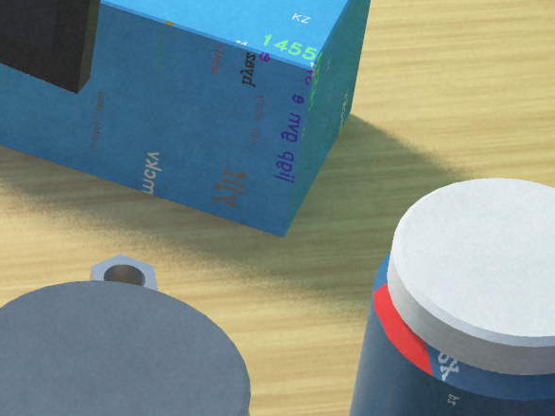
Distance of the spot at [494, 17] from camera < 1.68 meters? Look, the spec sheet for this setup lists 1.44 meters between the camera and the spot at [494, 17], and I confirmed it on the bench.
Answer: Yep.
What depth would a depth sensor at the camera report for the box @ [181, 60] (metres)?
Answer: 1.34
